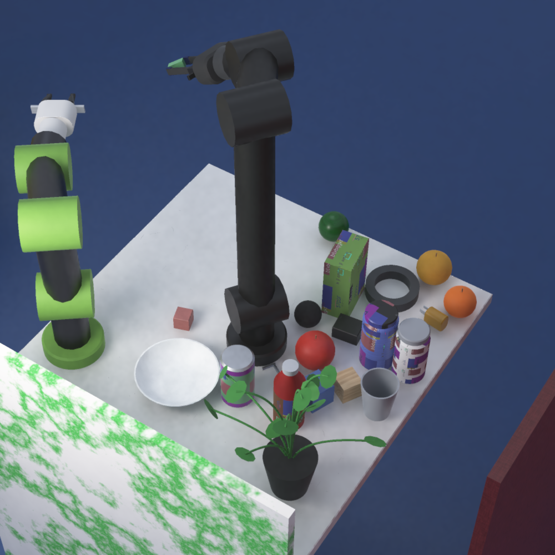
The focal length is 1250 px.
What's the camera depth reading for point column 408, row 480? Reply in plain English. Maybe 3.19 m.
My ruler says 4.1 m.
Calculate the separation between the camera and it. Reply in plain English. That's 4.1 m.
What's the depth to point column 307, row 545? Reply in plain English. Depth: 2.87 m.
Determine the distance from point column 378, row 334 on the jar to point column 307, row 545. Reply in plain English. Straight line: 0.55 m.
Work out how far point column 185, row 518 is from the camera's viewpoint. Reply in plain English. 2.81 m from the camera.
